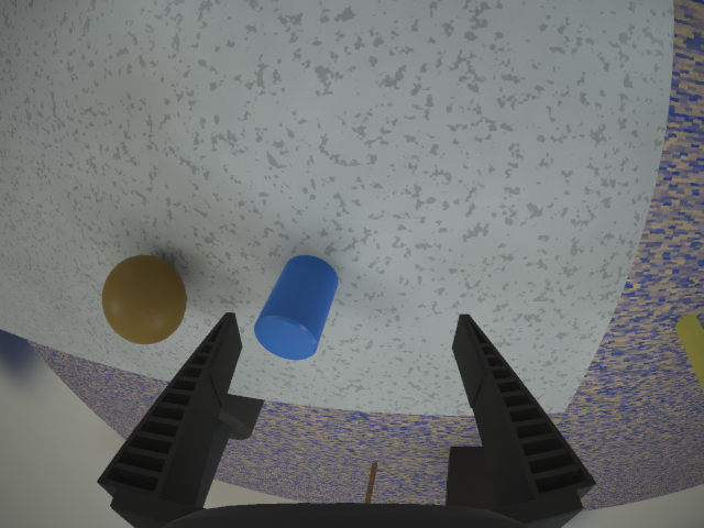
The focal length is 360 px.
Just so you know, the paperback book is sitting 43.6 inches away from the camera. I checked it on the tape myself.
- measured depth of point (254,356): 12.1 inches
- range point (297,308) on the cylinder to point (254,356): 5.8 inches
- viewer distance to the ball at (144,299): 8.2 inches
